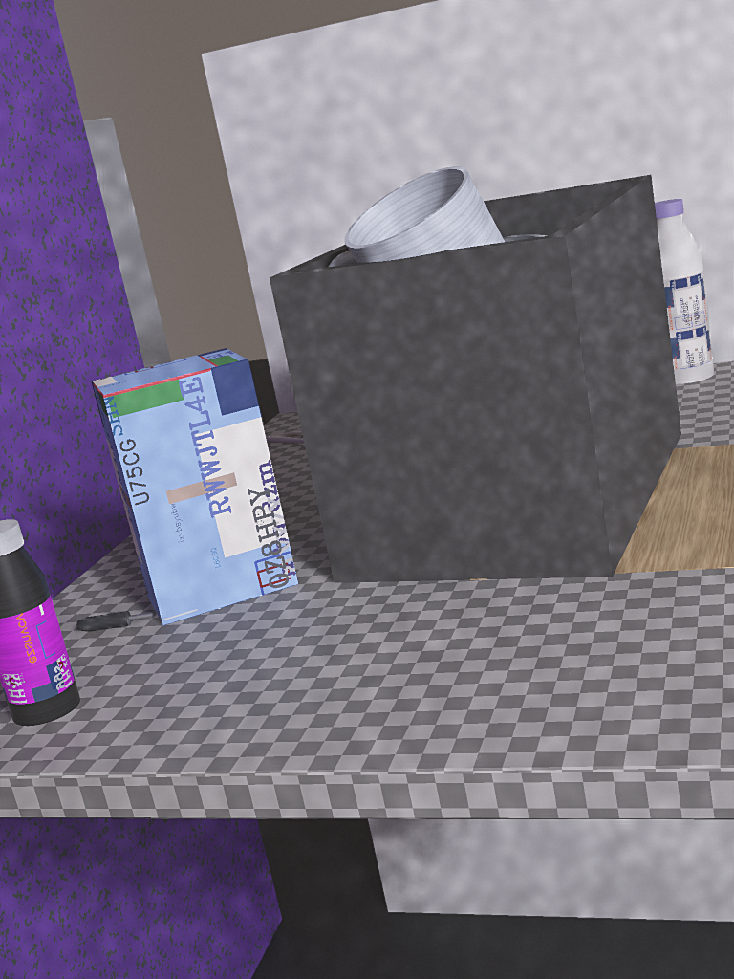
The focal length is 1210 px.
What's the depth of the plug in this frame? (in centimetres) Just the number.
85.5
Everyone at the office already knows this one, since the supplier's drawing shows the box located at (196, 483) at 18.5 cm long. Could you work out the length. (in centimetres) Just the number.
18.5
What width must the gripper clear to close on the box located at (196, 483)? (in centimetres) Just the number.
11.1
